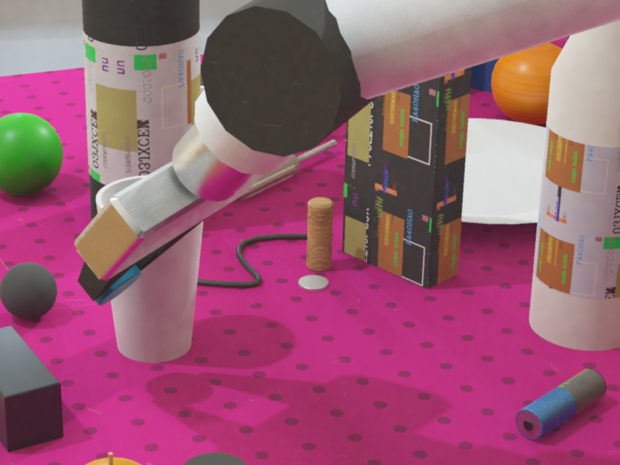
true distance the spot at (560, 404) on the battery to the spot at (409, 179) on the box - 228mm
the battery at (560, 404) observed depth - 1026mm
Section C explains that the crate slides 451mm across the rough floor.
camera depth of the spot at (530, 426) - 1016mm
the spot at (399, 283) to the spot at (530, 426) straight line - 222mm
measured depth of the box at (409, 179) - 1180mm
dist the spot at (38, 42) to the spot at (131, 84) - 1845mm
